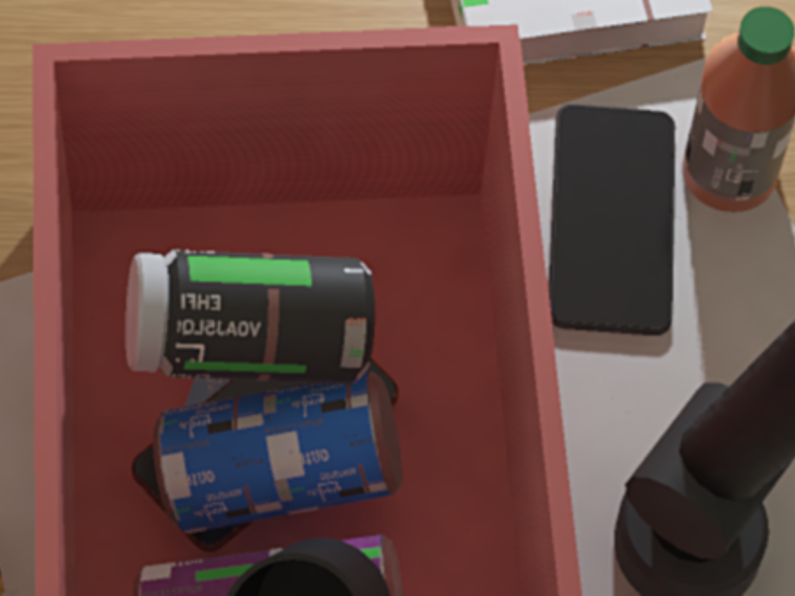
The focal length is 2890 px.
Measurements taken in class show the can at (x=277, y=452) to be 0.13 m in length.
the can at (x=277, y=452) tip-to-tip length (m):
0.13
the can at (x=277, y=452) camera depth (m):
1.53
